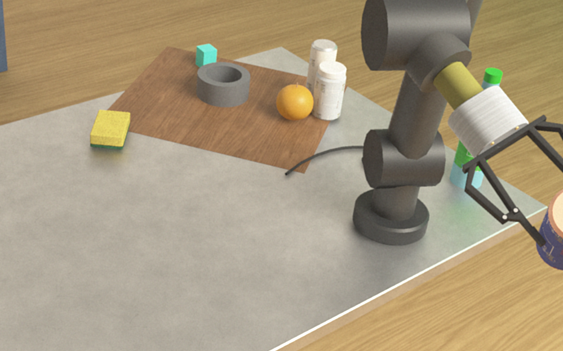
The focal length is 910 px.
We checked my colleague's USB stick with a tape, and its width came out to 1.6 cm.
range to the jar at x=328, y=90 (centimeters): 182
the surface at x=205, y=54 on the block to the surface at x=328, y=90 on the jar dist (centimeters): 32
